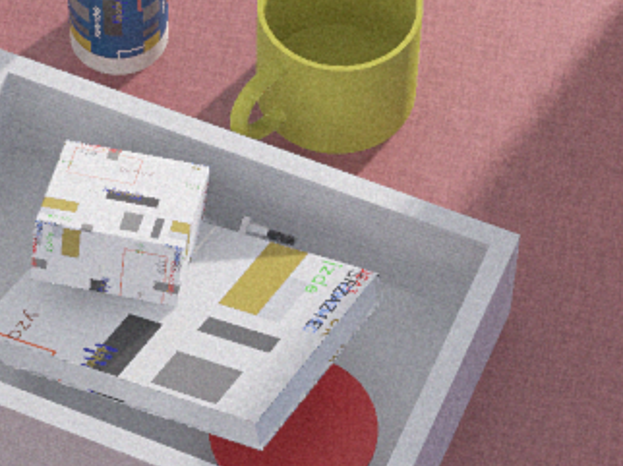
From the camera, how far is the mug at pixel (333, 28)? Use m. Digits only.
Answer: 1.92
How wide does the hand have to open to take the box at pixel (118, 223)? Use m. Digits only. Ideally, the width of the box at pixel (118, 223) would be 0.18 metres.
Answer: 0.08
